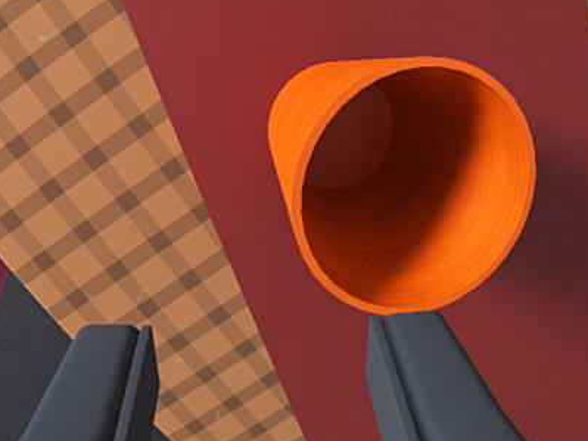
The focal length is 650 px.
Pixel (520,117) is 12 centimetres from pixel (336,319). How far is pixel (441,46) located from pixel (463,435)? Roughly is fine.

19 centimetres.

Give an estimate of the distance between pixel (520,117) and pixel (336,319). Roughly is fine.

12 centimetres.

